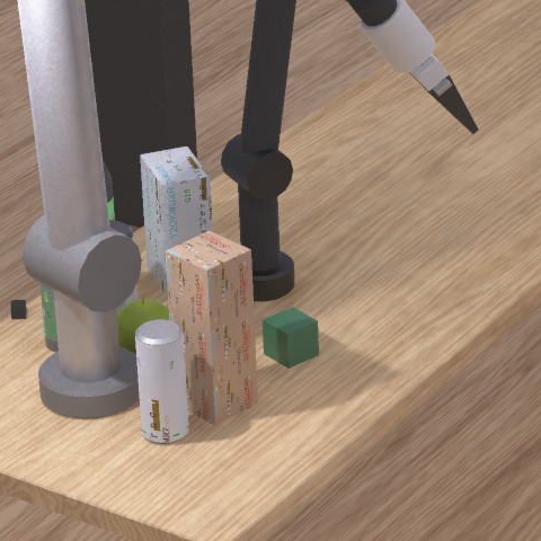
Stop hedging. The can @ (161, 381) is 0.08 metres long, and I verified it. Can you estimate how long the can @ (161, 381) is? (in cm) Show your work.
True size ~ 8.0 cm (your figure)
No estimate is needed, so the answer is 8.0 cm.
